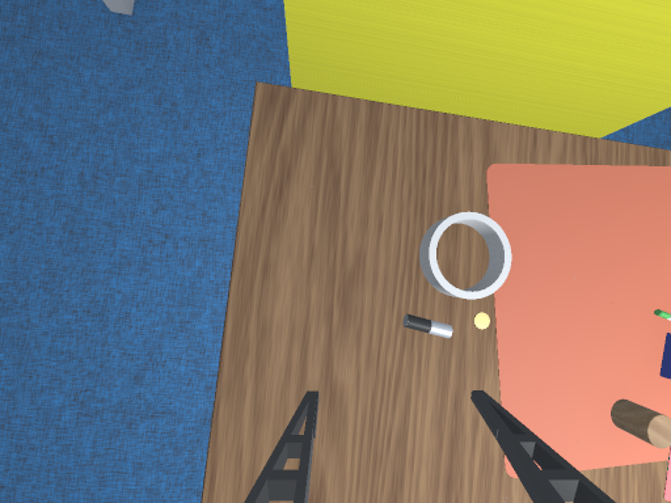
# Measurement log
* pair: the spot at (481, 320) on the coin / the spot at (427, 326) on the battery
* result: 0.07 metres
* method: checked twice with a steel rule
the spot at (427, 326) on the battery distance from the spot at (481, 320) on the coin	0.07 metres.
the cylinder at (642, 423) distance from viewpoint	0.278 metres.
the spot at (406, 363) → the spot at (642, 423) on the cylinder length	0.253 metres.
